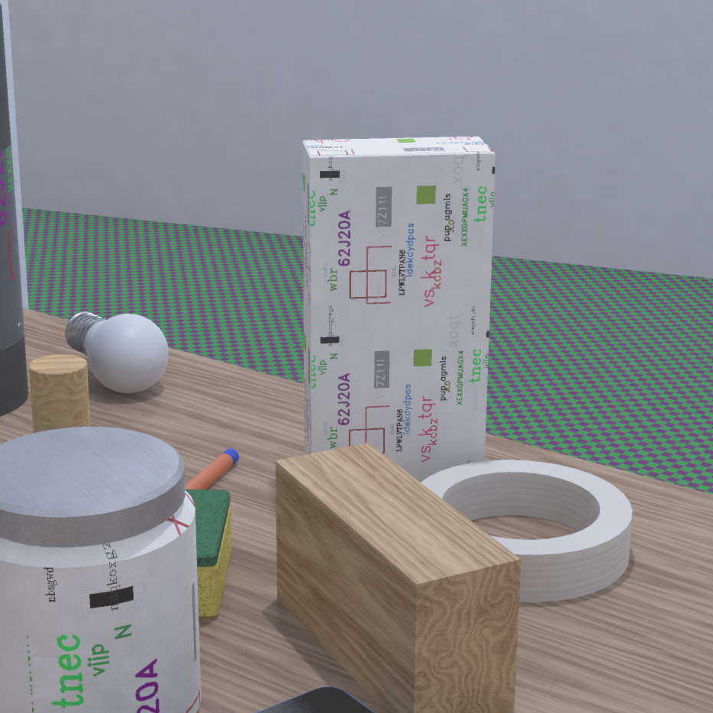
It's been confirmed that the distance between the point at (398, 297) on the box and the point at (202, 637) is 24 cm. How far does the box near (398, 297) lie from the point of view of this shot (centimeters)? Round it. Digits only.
94
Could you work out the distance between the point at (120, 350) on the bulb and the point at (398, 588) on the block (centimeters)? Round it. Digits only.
45
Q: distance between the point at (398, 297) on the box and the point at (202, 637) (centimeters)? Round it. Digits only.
24
